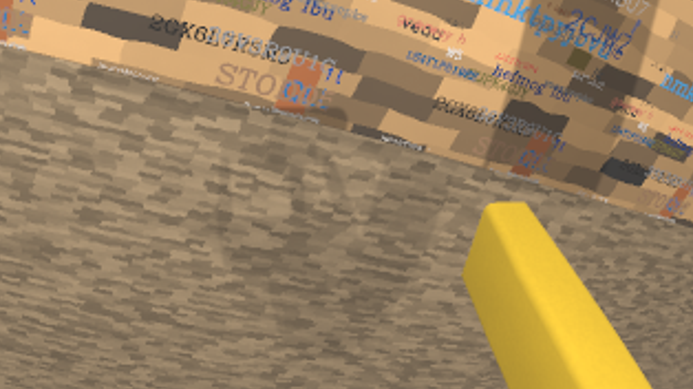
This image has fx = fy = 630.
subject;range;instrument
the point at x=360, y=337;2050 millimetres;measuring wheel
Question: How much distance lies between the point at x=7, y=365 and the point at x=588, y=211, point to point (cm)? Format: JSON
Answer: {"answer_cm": 196.7}

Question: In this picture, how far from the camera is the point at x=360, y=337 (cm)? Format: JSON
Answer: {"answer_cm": 205}

